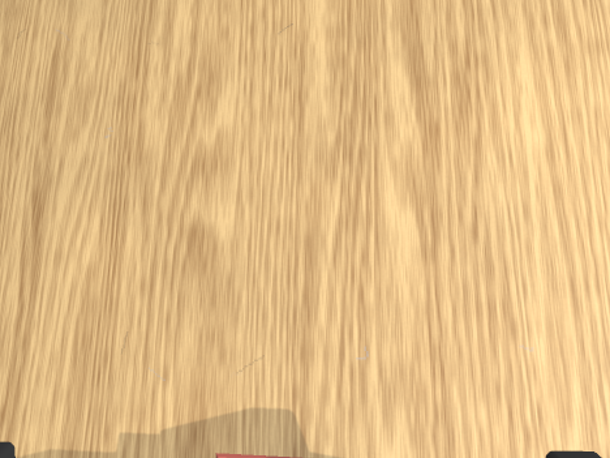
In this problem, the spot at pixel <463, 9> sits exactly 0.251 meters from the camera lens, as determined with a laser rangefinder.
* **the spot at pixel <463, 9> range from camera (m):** 0.251
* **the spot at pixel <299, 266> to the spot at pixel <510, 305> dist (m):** 0.067
